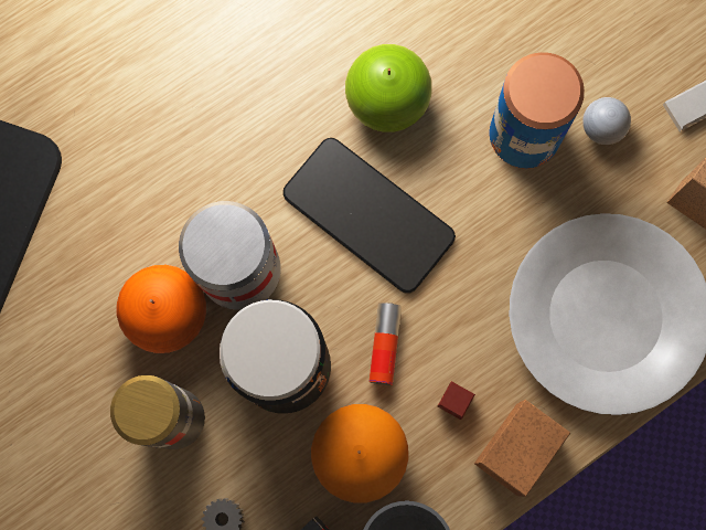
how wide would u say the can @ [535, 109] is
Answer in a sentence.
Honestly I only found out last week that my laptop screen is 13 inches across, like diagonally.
It's about 2.5 inches across.
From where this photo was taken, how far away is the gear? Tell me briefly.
About 36.2 inches from the camera.
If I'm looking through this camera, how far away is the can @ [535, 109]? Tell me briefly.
34.6 inches from the camera.
